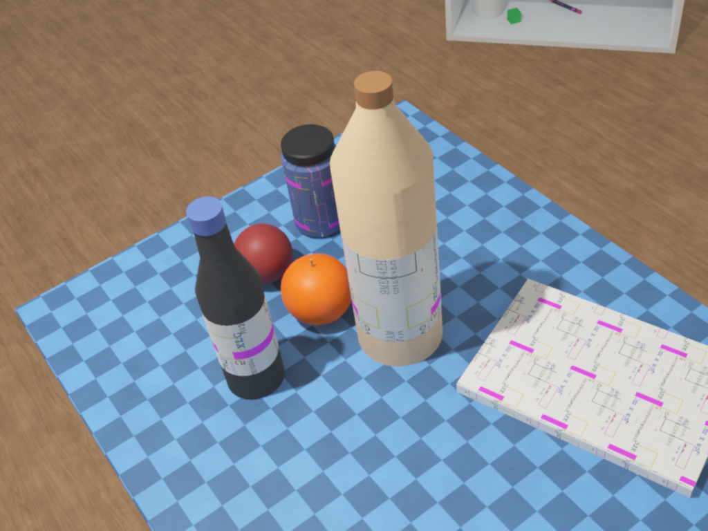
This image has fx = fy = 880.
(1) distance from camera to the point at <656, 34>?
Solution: Approx. 2330 mm
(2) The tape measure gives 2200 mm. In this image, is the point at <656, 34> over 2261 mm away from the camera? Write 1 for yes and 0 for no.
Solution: 0
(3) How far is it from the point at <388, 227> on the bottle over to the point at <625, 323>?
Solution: Approx. 271 mm
